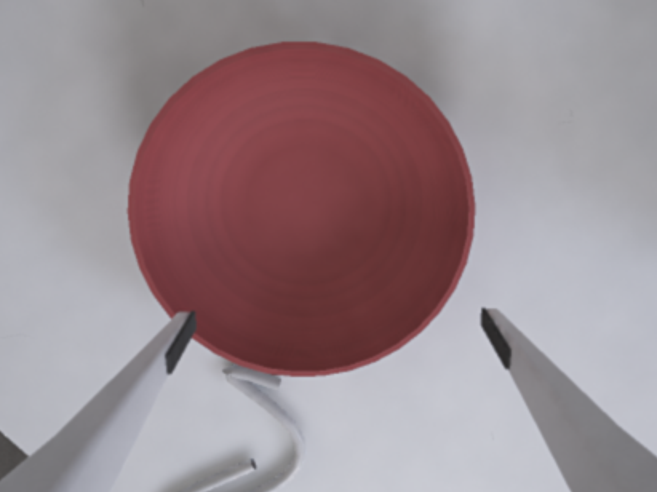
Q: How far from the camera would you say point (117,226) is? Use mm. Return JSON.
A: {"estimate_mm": 293}
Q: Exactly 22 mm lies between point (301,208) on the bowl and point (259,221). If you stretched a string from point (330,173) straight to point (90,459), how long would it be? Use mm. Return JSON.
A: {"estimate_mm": 201}
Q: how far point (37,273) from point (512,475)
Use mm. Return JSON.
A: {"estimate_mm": 292}
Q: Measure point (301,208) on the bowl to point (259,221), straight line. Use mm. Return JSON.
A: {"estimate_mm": 22}
